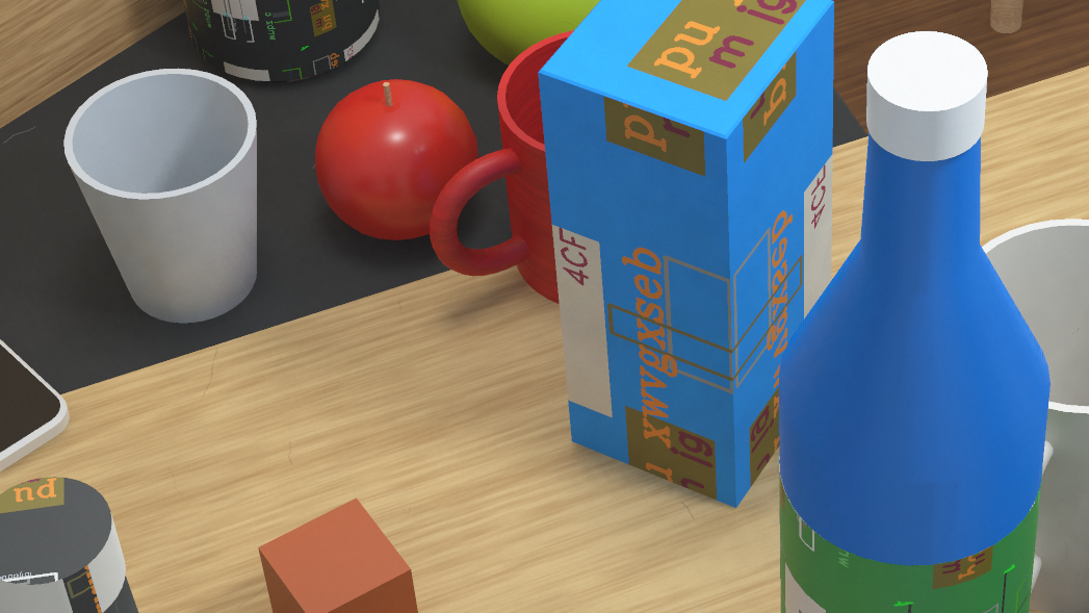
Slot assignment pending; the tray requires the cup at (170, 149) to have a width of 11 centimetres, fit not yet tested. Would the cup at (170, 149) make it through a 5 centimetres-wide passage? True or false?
false

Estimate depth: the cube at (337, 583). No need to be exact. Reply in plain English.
Depth: 93 centimetres.

